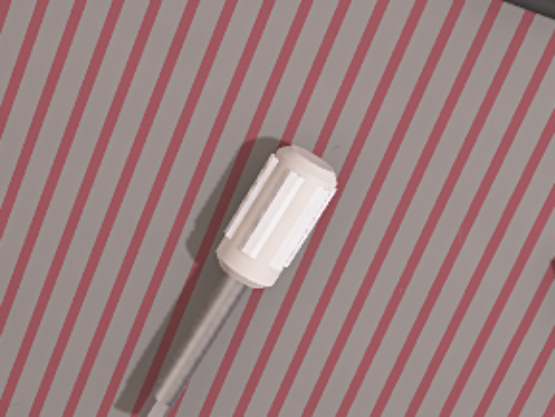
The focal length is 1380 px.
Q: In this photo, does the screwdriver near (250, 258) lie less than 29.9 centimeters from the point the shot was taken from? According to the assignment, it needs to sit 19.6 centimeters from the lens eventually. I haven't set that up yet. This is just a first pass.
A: no
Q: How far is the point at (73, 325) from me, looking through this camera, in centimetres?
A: 46.4 centimeters
